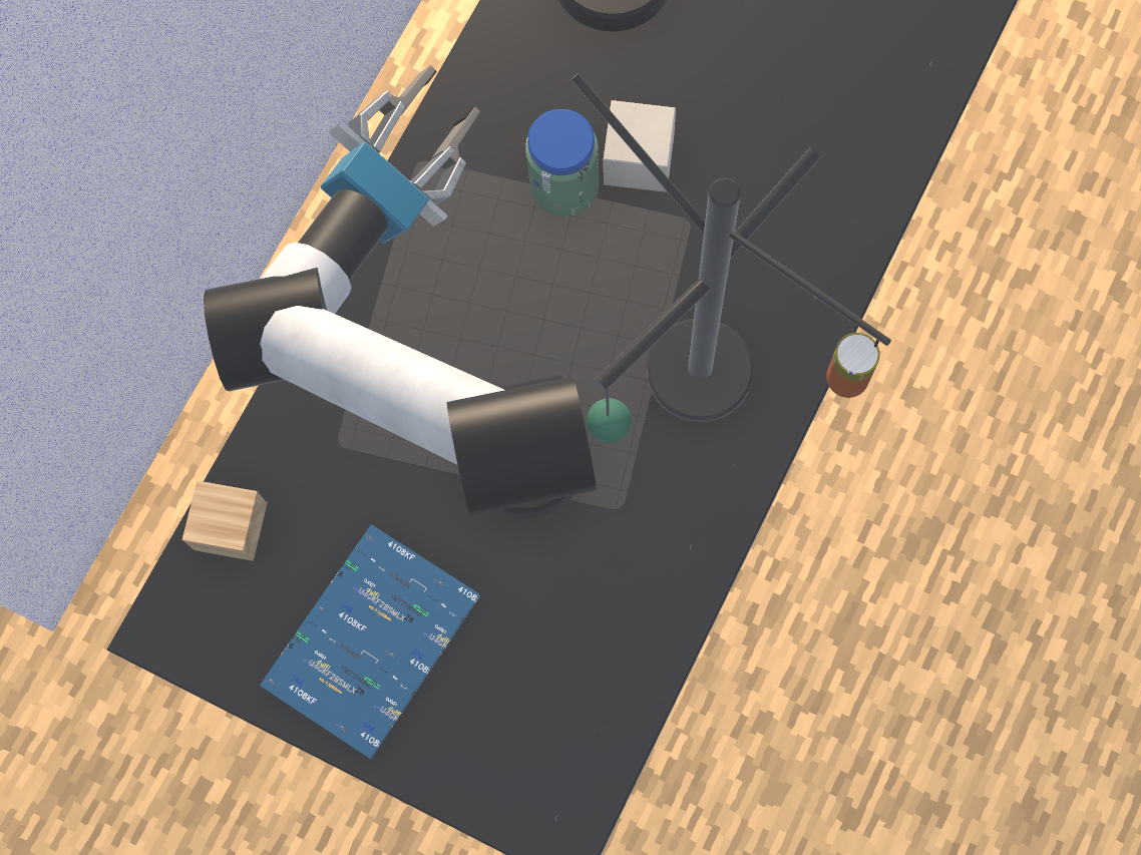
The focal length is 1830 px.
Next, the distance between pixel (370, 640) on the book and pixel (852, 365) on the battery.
Somewhere around 60 cm.
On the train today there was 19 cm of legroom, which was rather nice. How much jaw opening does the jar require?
Around 7 cm, I'd say.
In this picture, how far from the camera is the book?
171 cm, roughly.
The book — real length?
It's 18 cm long.
